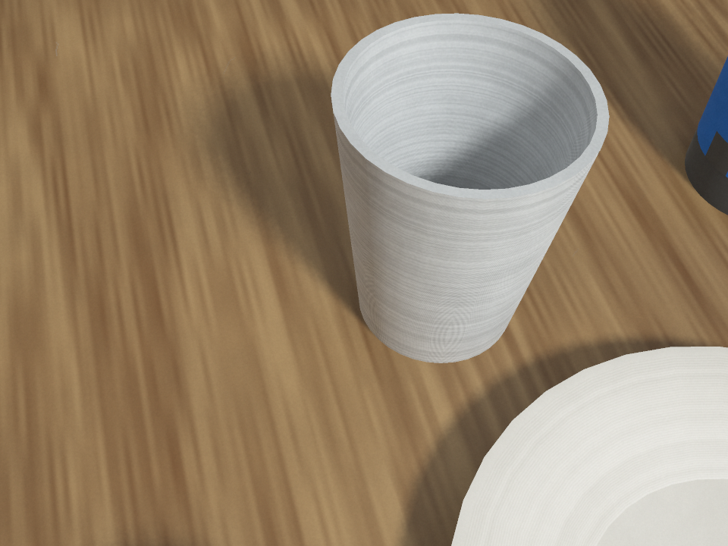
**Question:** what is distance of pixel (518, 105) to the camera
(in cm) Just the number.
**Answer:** 27

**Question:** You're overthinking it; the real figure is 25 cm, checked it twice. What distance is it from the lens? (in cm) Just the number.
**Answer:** 25

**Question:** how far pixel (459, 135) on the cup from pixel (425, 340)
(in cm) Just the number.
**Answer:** 6

